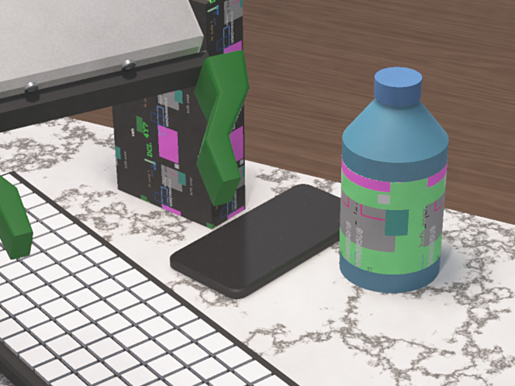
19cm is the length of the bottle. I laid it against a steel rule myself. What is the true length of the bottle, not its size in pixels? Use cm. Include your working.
Actual size ~ 19.0 cm (given)
There's nothing to calculate: the length is 19.0 cm.
